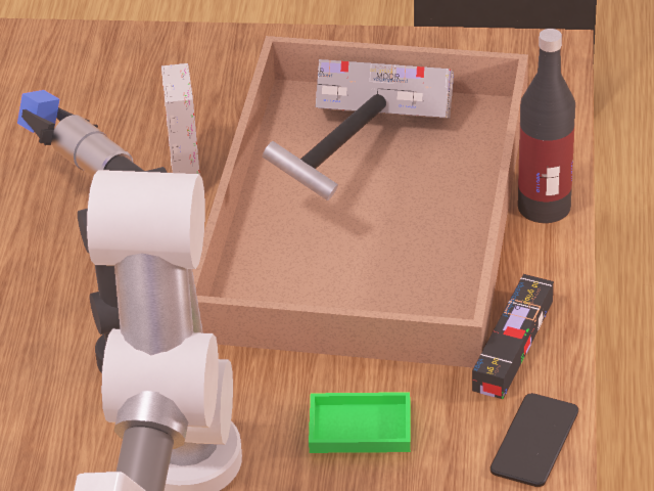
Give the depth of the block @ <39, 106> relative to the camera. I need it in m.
3.27

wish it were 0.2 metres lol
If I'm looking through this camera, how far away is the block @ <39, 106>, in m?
3.27

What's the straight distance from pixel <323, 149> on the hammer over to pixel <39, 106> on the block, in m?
0.41

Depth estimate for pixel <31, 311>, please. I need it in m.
3.17

